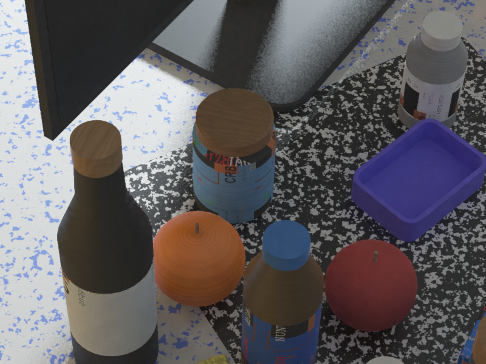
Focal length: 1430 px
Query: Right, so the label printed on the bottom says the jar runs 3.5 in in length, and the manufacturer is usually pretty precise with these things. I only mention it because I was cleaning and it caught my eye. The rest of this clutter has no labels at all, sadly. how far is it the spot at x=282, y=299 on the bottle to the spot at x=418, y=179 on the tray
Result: 8.1 in
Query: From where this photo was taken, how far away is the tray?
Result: 37.2 in
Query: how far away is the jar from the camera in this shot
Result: 34.1 in
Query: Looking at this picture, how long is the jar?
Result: 3.5 in
